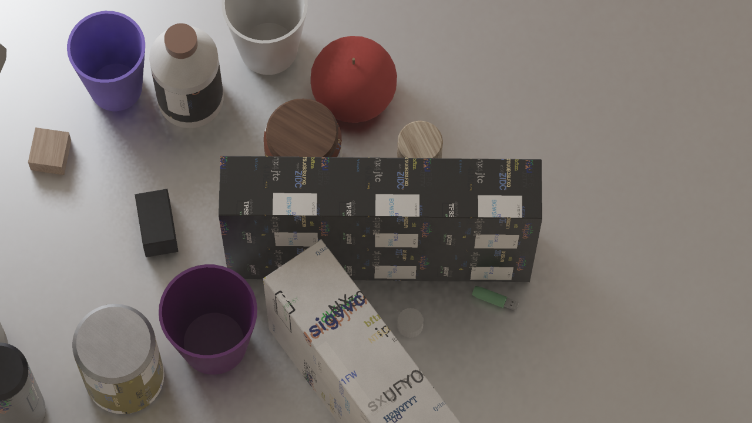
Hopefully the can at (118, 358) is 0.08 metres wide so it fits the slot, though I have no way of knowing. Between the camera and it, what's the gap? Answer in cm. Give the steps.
Actual span ≈ 7.2 cm
Opposite edges: (78, 369), (158, 348)
Span in the image = √((158 − 78)² + (369 − 348)²) = 83 px
Focal length ≈ 2490 px
Depth = focal length × actual span ÷ span in the image = 2490 × 7.2 ÷ 83 = 216.0 cm
